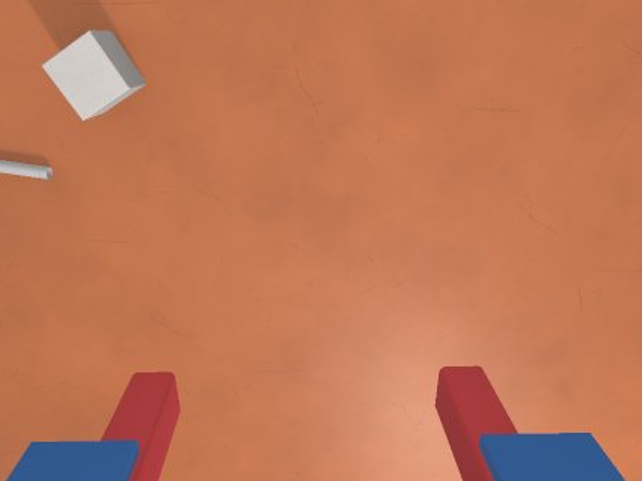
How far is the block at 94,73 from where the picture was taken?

roughly 210 mm

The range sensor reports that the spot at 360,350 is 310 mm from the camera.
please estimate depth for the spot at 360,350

310 mm

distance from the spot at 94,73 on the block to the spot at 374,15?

roughly 134 mm

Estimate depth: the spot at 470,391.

roughly 106 mm

